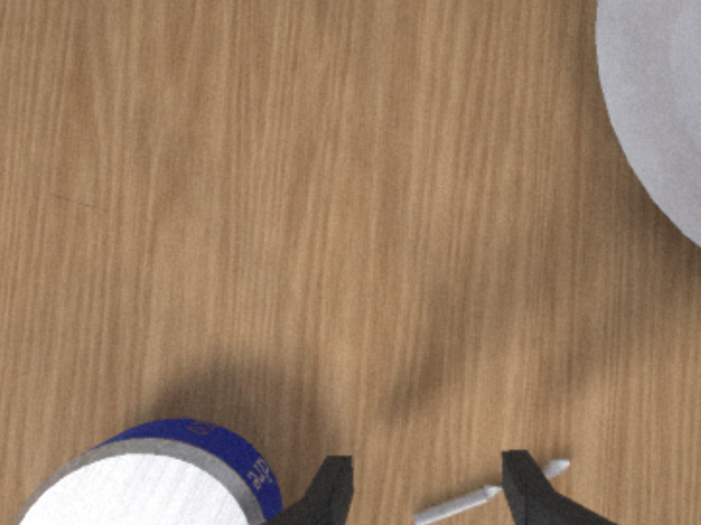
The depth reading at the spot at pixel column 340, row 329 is 0.191 metres.
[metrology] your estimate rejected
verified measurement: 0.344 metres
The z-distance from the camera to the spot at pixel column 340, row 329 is 0.344 metres.
